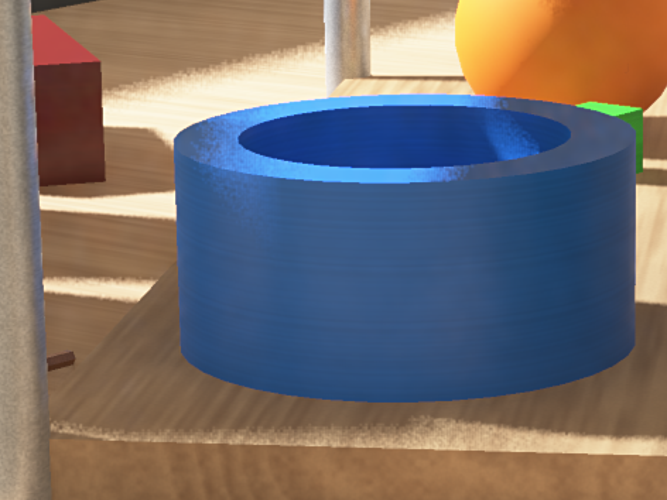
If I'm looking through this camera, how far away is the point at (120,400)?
About 62.2 cm
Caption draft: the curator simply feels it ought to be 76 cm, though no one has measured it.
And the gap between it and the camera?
About 62.2 cm
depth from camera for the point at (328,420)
About 60.4 cm
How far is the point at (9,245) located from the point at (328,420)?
About 7.8 cm
